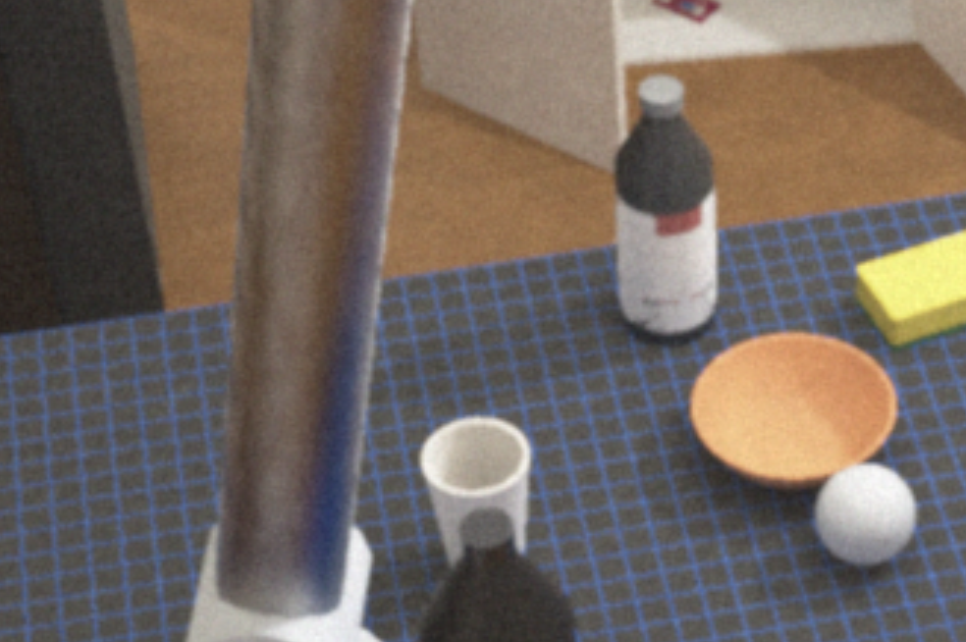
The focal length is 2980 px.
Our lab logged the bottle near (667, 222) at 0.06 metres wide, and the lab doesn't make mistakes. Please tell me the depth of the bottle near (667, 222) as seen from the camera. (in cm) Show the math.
Real span = 6.0 cm (from the question)
Endpoints: (616, 214), (713, 209)
Apparent span = √((713 − 616)² + (214 − 209)²) = 97 px
Distance = focal length × real span / apparent span = 2980 × 6.0 / 97 = 184.3 cm
